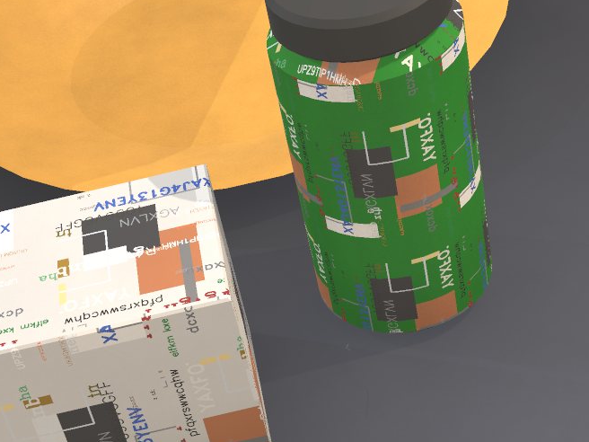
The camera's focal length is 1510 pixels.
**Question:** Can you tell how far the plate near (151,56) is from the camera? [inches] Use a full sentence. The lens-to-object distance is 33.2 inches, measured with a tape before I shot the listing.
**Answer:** The distance from the camera to the plate near (151,56) is 33.2 inches.

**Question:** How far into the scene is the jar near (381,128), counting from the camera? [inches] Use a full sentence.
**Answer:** The distance between the lens and the jar near (381,128) is 22.4 inches.

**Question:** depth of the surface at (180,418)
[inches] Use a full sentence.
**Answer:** The distance from the camera to the surface at (180,418) is 22.5 inches.

